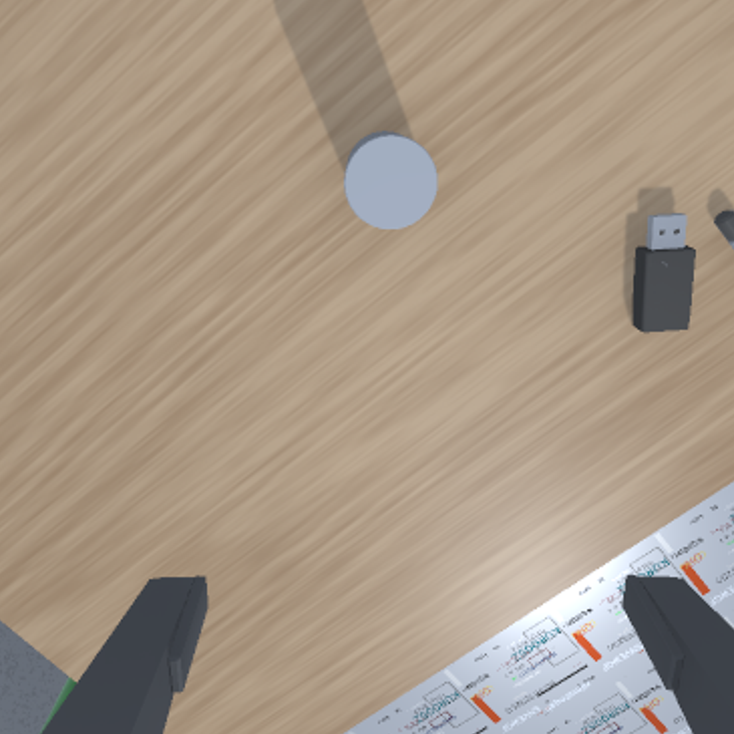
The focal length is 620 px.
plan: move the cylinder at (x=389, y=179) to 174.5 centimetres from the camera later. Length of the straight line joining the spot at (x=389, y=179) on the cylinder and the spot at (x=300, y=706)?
25.3 centimetres
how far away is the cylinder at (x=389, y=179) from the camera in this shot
17.4 centimetres
